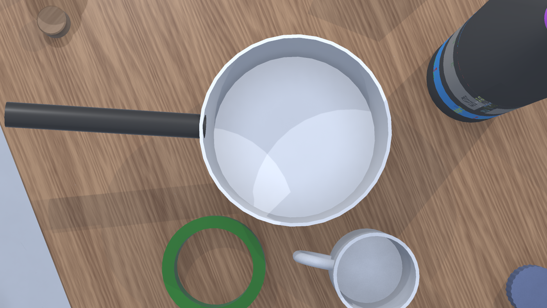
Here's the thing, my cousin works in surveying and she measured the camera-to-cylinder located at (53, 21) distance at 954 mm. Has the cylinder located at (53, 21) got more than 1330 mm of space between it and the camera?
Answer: No.
